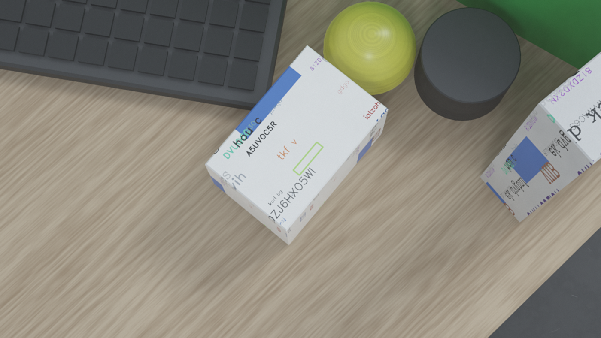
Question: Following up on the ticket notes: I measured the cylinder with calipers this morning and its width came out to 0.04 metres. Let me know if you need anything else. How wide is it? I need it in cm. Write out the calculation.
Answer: True size ≈ 4.0 cm, as given
Answer: 4.0 cm
